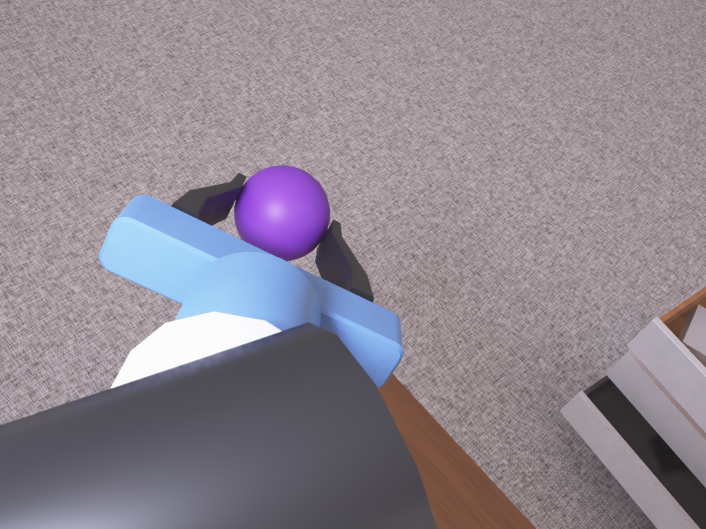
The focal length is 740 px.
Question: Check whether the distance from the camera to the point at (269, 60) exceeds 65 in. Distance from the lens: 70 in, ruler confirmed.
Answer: Yes

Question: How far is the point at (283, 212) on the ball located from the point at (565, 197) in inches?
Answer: I get 56.1 in.

